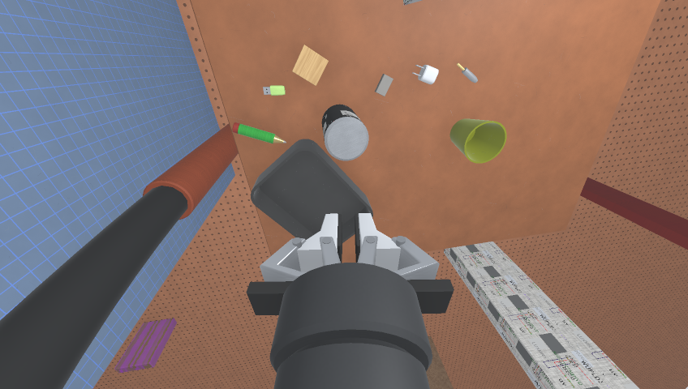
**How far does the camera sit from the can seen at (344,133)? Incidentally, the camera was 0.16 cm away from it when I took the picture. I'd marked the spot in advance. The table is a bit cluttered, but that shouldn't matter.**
0.16 cm can't be right. It looks like about 35.9 cm.

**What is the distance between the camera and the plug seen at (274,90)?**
Somewhere near 42.4 cm.

